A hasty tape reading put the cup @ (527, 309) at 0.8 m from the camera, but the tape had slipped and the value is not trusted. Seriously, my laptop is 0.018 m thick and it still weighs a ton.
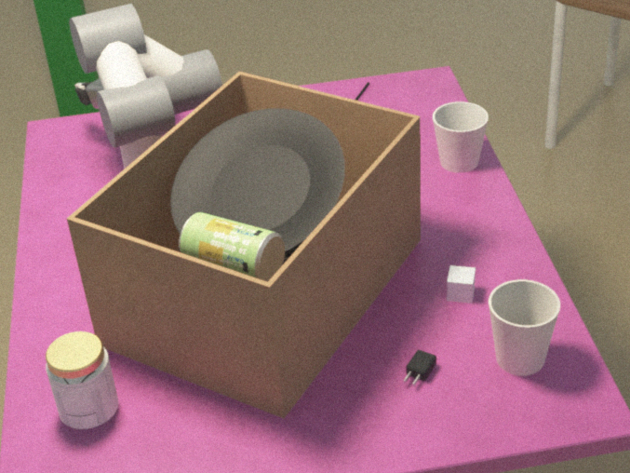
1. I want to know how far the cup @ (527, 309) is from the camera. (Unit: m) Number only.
1.5
